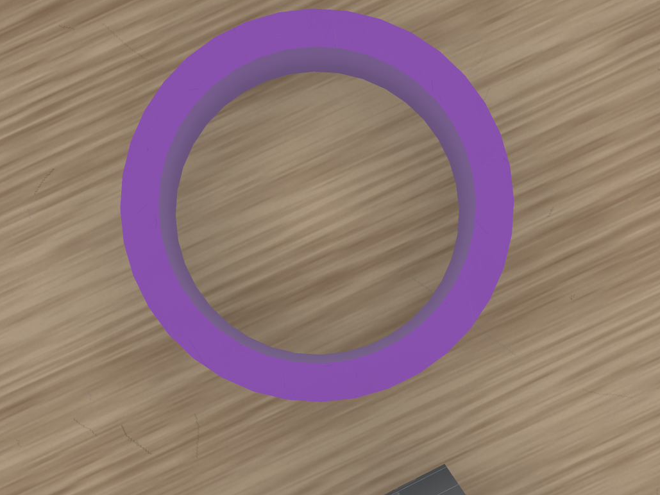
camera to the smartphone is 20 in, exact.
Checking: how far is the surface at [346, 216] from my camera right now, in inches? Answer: 17.6
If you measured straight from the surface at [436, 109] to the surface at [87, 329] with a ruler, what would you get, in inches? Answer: 4.4
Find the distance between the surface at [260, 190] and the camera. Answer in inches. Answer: 17.6
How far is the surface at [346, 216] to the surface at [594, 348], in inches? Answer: 3
